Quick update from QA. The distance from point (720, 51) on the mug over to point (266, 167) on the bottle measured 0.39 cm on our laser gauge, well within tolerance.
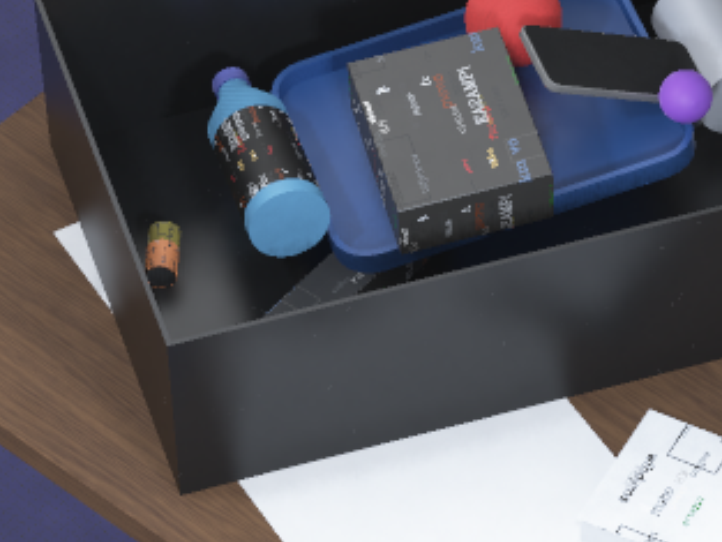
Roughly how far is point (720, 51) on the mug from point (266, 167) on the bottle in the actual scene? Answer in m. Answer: About 0.39 metres, going by the photo. Is 0.39 cm a typo?
